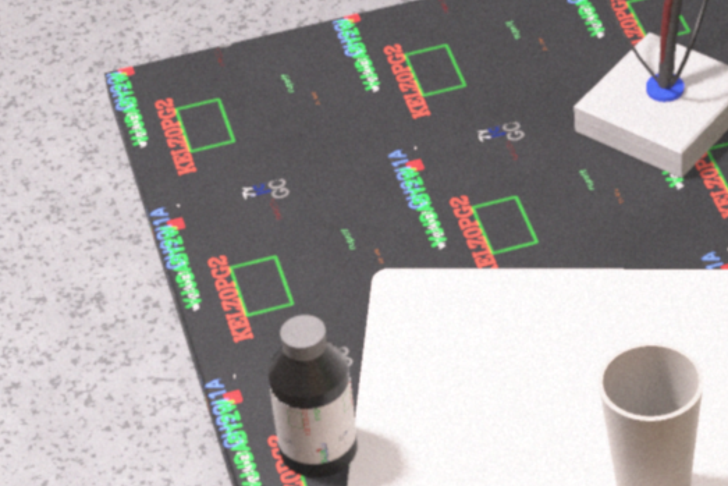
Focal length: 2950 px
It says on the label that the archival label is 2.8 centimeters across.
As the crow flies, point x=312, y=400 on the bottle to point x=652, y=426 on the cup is 24 centimeters.
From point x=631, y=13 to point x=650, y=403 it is 49 centimeters.
